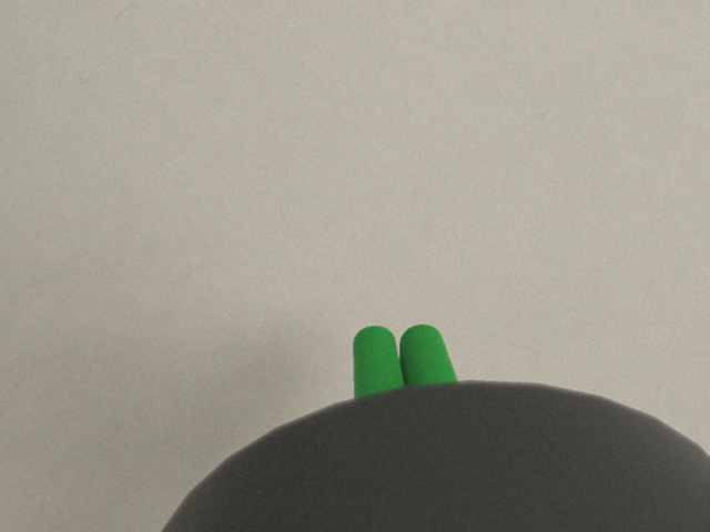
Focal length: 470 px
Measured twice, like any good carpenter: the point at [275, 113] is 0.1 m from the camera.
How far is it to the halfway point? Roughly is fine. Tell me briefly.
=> That comes to 0.05 m.
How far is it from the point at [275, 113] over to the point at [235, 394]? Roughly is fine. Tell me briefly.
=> I get 0.08 m.
